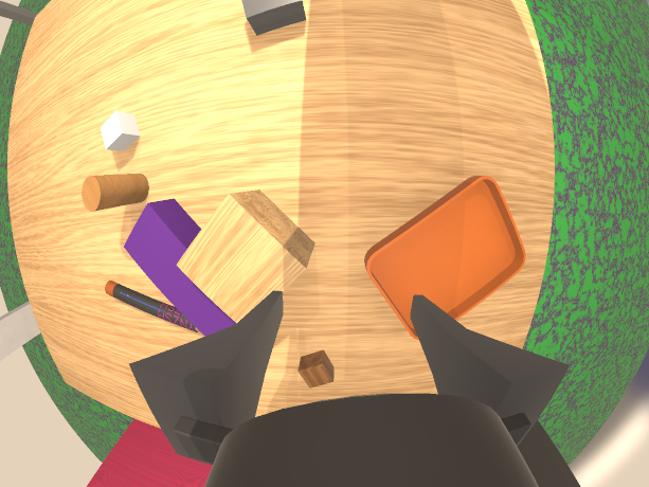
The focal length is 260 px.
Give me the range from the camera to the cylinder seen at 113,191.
14.1 centimetres
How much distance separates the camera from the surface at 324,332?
20.5 centimetres
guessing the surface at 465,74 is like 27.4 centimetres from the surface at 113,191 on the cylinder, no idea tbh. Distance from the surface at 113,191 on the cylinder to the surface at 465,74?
27.7 centimetres
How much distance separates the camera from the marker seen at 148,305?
19.4 centimetres
